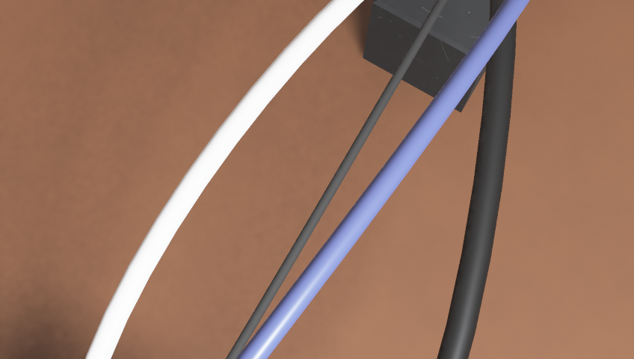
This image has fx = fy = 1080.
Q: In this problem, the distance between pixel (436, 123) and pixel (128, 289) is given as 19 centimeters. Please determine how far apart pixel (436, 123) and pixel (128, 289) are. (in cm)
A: 19 centimeters
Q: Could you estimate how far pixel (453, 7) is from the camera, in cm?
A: 65.7 centimeters
